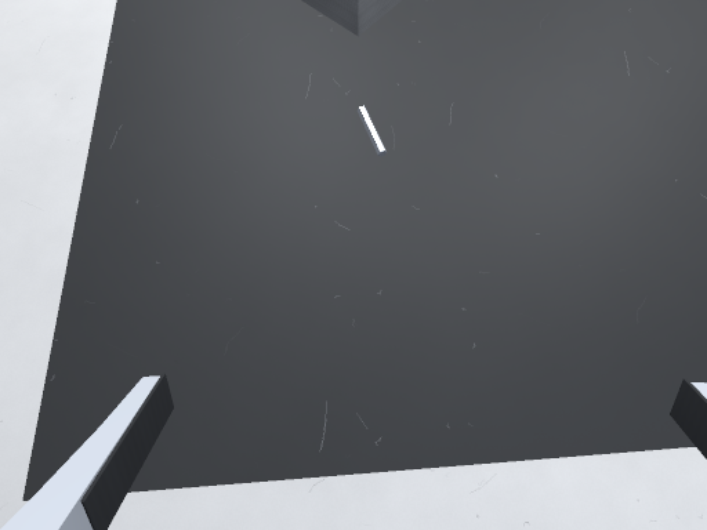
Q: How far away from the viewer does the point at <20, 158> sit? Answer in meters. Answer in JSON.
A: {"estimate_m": 0.272}
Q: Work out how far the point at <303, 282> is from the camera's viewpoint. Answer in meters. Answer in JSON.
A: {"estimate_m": 0.237}
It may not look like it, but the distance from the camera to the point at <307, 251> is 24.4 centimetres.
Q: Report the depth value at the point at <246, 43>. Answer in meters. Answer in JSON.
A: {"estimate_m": 0.305}
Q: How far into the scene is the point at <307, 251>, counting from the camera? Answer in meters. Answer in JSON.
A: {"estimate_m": 0.244}
